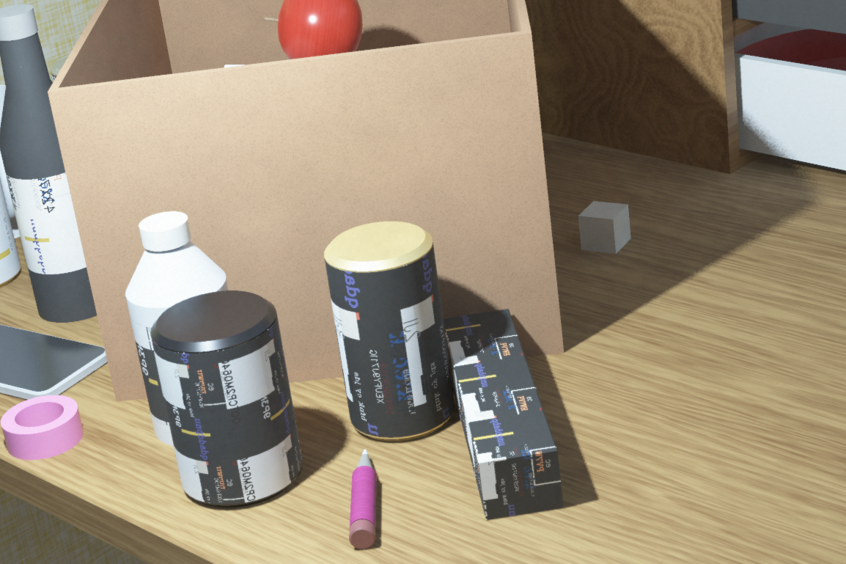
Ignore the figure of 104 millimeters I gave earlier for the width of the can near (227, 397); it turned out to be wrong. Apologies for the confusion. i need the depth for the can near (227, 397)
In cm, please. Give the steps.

Physical size ≈ 7.3 cm
Edges: (166, 412), (289, 386)
Size in the image = √((289 − 166)² + (412 − 386)²) = 126 px
Focal length ≈ 1750 px
Depth = focal length × physical size / size in the image = 1750 × 7.3 / 126 = 101.4 cm
